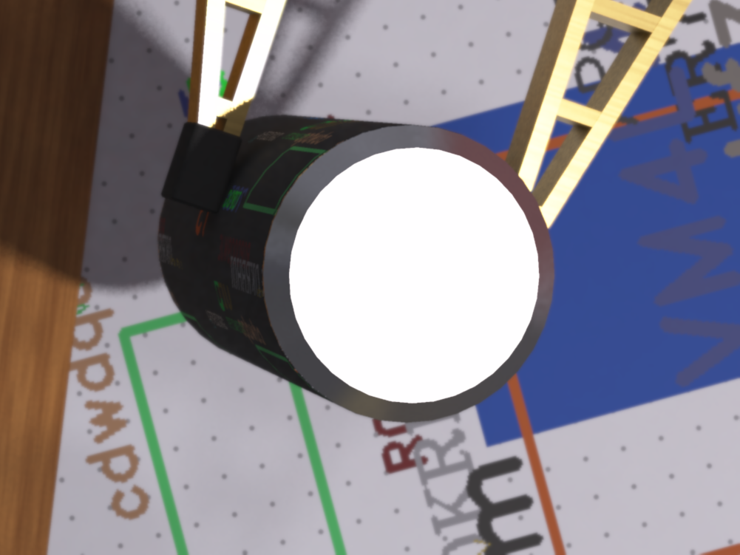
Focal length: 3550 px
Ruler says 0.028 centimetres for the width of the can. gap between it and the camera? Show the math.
0.028 centimetres can't be right, so I'll go by the picture.
Real size ~ 5.2 cm
Edges: (296, 384), (420, 125)
Size in pixels = sqrt((420 - 296)**2 + (384 - 125)**2) = 287 px
Distance from the camera = focal length * real size / size in pixels = 3550 * 5.2 / 287 = 64.3 cm
